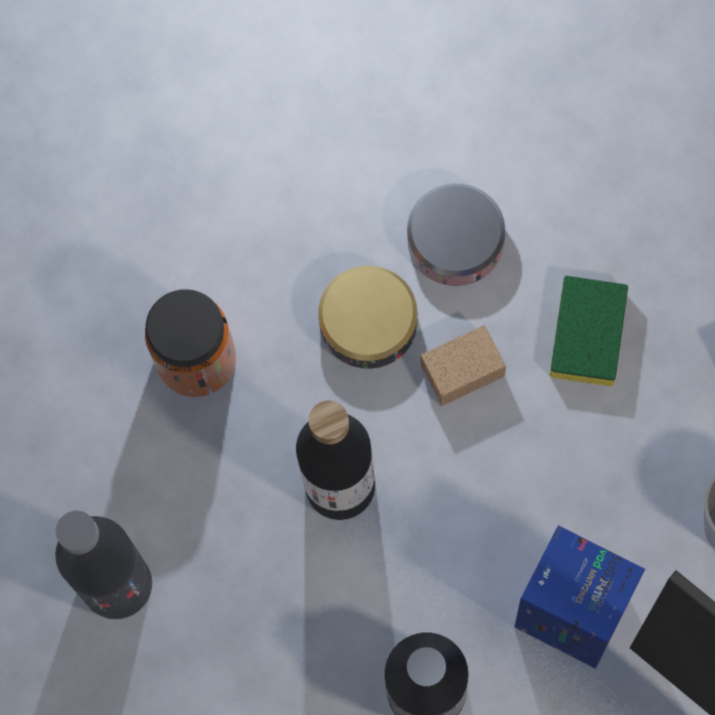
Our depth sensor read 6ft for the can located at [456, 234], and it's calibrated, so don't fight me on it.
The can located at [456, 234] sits 6ft from the camera.
